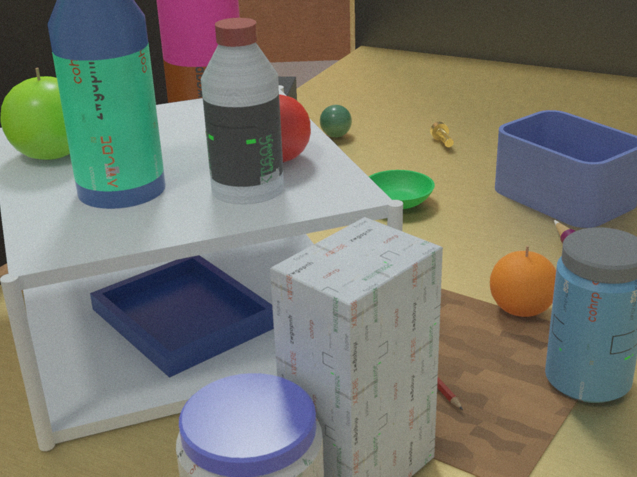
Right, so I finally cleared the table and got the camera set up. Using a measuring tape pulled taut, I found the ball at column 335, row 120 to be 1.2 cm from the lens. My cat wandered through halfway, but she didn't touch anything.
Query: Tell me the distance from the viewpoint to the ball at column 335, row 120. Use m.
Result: It looks closer to 1.167 m, so I'd double-check that 1.2 cm.
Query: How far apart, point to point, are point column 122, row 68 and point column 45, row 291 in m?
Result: 0.289 m
